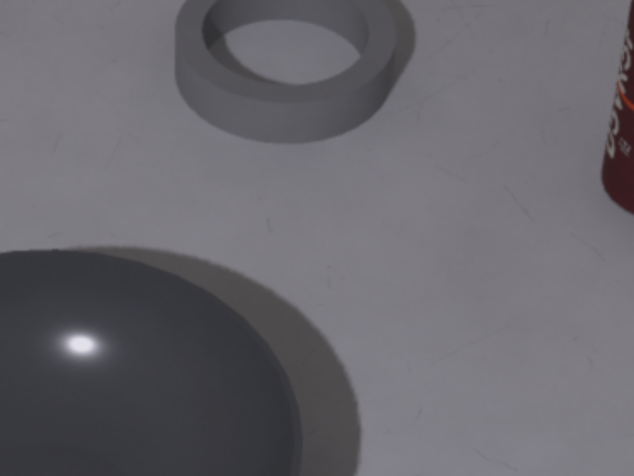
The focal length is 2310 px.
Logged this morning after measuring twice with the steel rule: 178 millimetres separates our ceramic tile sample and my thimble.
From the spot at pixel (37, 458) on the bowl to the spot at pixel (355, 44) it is 289 millimetres.
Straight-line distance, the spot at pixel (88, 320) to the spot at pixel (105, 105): 167 millimetres.
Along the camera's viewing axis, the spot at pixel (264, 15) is 1094 millimetres out.
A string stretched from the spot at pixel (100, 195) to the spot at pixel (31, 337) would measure 112 millimetres.
